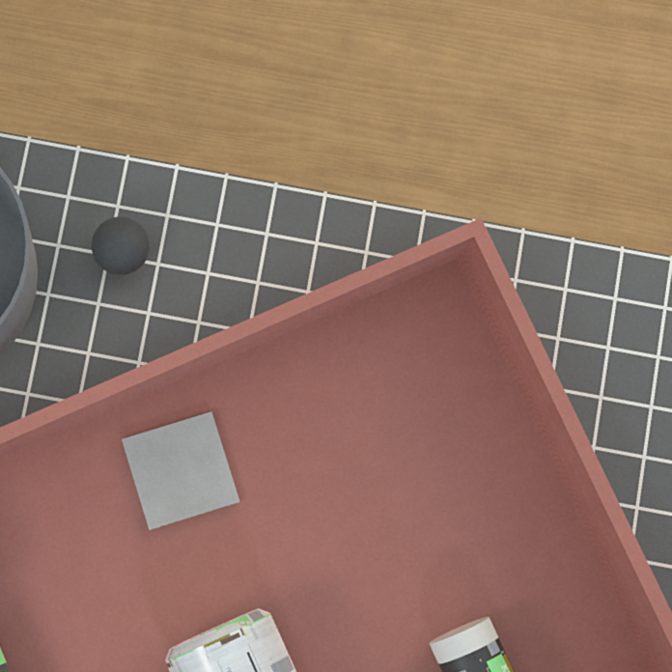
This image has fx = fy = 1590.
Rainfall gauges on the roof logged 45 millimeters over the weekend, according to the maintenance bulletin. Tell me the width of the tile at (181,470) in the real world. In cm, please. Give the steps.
Distance from the camera ≈ 114.6 cm
Edges: (135, 484), (225, 457)
Apparent size = √((225 − 135)² + (484 − 457)²) = 94 px
True size = distance from the camera × apparent size ÷ focal length = 114.6 × 94 ÷ 1590 = 6.8 cm
